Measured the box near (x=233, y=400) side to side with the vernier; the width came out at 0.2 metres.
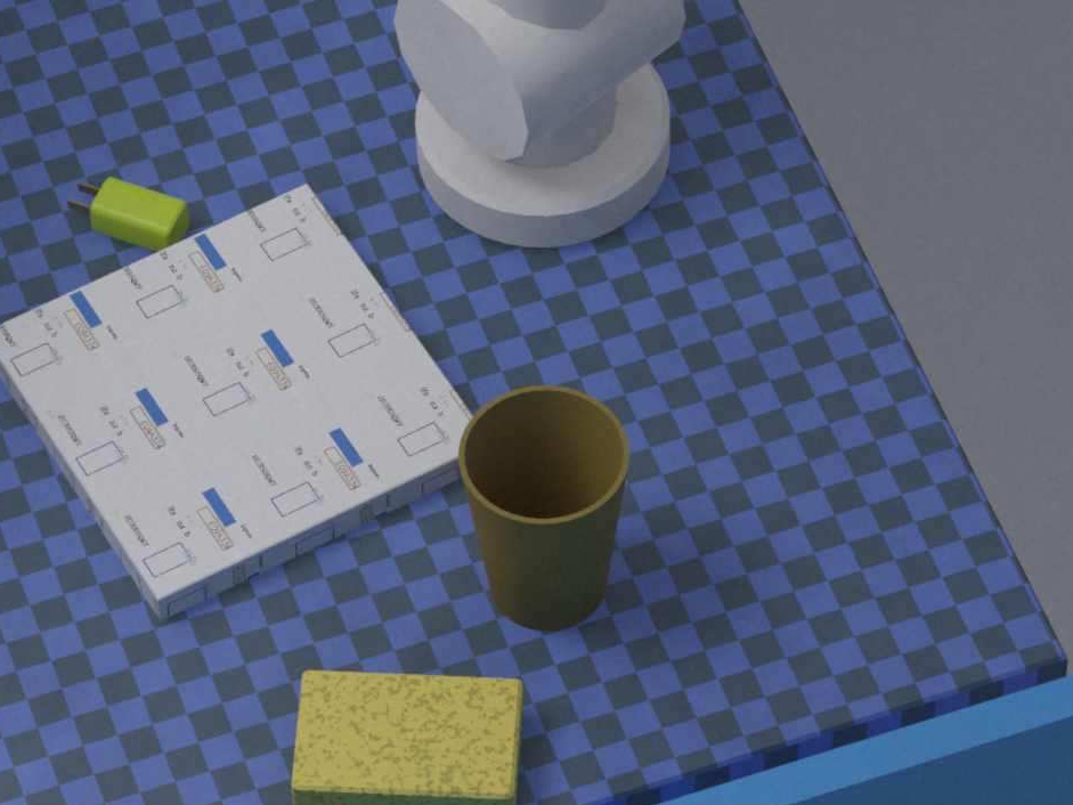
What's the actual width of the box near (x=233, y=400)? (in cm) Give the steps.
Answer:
Physical span ≈ 20.0 cm, as given
There's nothing to calculate: the width is 20.0 cm.
